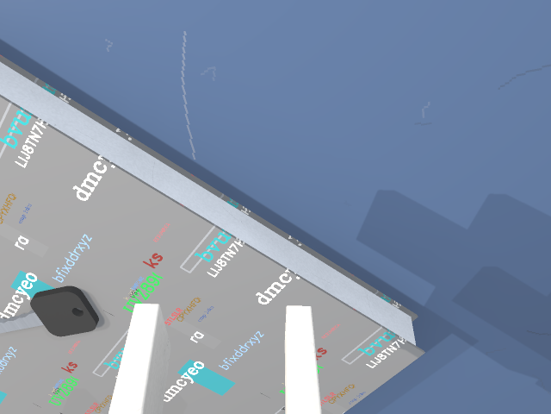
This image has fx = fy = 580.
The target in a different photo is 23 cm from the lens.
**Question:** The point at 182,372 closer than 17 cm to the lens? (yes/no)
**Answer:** no

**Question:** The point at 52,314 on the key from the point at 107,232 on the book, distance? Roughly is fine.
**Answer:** 4 cm

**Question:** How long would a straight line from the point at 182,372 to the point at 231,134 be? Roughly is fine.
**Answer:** 9 cm

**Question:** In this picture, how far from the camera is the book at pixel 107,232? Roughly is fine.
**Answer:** 18 cm

